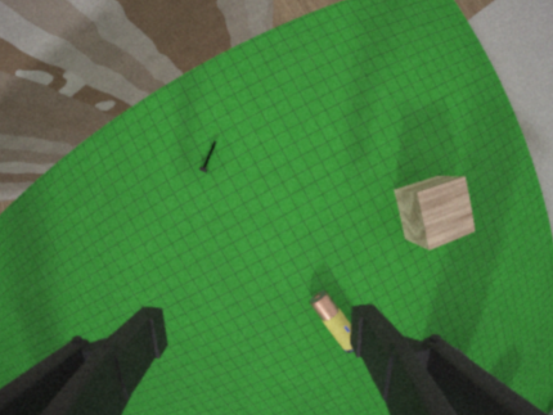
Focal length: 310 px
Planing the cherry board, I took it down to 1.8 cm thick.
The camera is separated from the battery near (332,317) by 20 cm.
